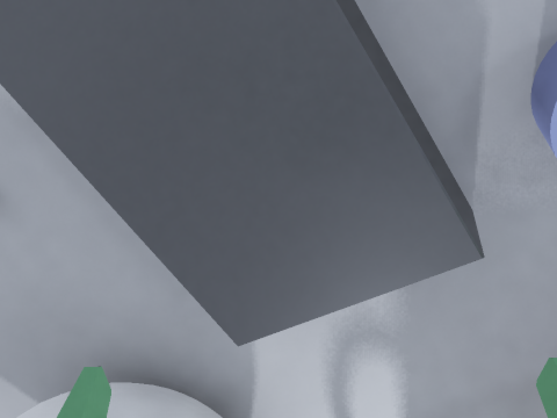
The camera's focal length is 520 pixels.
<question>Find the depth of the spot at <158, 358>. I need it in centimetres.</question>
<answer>Around 31.1 cm.</answer>
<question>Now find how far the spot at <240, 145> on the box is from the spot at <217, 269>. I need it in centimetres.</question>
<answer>Around 6 cm.</answer>
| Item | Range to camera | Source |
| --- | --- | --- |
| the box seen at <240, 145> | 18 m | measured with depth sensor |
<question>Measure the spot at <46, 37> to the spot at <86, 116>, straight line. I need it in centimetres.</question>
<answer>Around 2.9 cm.</answer>
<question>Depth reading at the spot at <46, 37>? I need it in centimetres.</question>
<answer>Around 17.4 cm.</answer>
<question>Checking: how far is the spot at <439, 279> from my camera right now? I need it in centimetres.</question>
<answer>Around 24.3 cm.</answer>
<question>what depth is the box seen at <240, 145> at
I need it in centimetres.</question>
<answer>About 18.4 cm, going by the photo. Is 18 m a typo?</answer>
